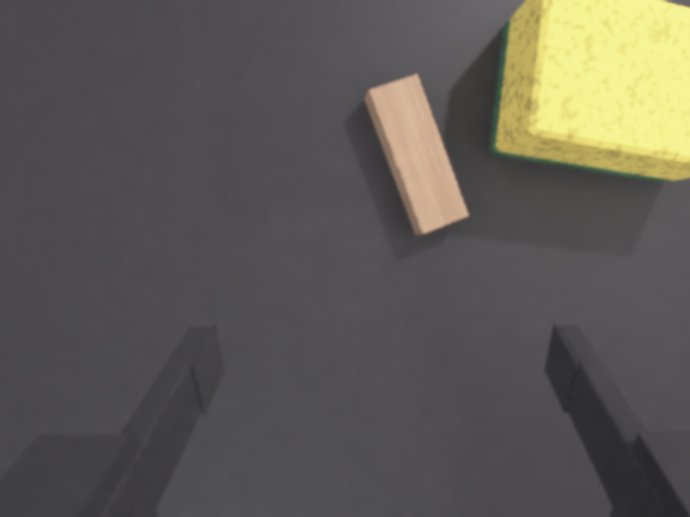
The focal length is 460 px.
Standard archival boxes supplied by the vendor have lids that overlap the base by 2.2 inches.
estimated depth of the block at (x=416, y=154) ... 7.2 inches
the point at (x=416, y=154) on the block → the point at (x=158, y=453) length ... 5.3 inches
